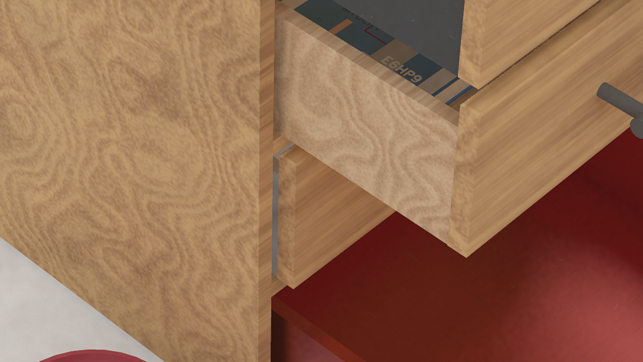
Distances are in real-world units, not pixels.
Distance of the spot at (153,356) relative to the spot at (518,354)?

215 millimeters or so.

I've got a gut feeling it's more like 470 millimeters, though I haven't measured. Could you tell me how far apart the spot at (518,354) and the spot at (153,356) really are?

Close to 215 millimeters.

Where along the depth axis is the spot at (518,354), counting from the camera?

It's roughly 1250 millimeters from the lens.

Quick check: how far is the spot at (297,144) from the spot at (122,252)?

Around 192 millimeters, point to point.

